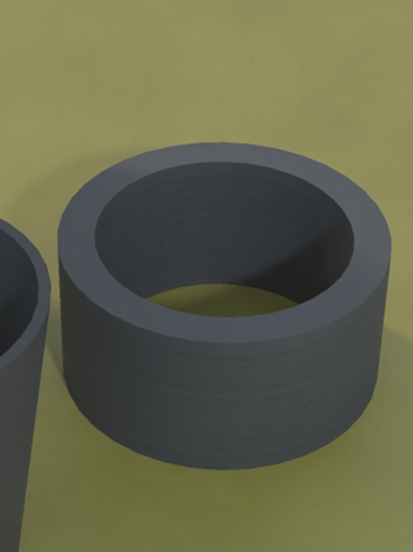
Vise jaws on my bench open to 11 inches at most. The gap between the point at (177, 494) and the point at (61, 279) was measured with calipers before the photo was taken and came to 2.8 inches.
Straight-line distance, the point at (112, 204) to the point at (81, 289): 1.8 inches.
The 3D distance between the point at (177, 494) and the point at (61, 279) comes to 2.8 inches.
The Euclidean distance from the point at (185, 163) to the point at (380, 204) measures 3.8 inches.
